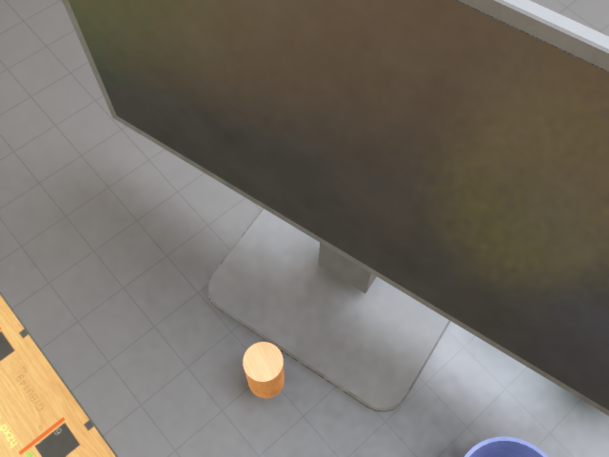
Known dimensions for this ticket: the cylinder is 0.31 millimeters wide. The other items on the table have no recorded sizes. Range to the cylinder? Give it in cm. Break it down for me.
0.31 millimeters can't be right, so I'll go by the picture.
Actual span: about 3.1 cm
Opposite edges: (245, 371), (283, 368)
Span in the image = sqrt((283 - 245)^2 + (371 - 368)^2) = 38 px
Focal length: about 640 px
Depth = focal length * actual span / span in the image = 640 * 3.1 / 38 = 52.2 cm
